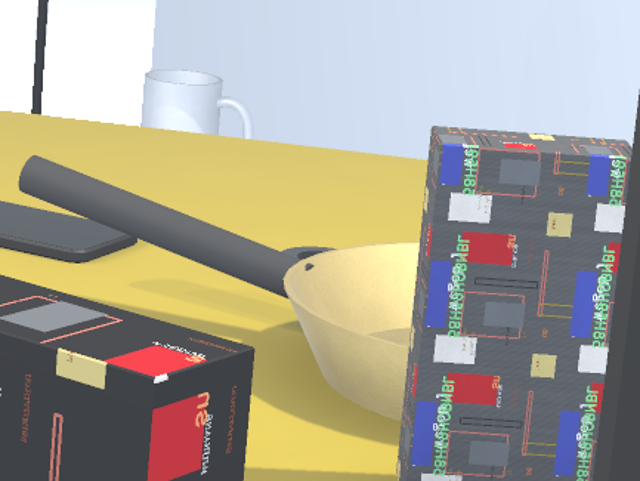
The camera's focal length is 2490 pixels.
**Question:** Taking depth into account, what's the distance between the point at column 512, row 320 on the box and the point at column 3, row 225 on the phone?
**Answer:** 19.2 in

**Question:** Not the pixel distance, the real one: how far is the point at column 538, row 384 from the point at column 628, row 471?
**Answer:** 6.7 in

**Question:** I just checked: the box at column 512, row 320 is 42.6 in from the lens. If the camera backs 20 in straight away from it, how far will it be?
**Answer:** 62.6 in

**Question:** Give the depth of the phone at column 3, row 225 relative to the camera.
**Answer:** 58.5 in

